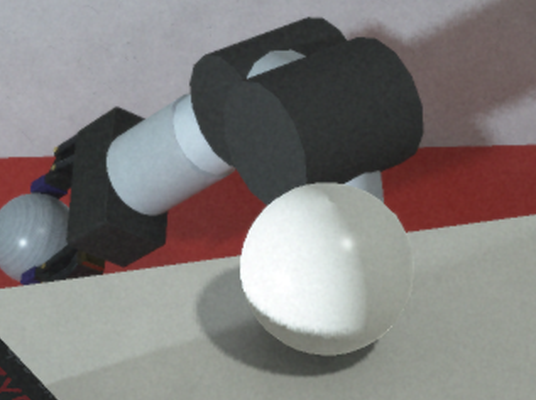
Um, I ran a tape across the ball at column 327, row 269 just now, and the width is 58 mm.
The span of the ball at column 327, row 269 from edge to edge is 58 mm.
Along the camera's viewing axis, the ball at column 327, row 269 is 700 mm out.
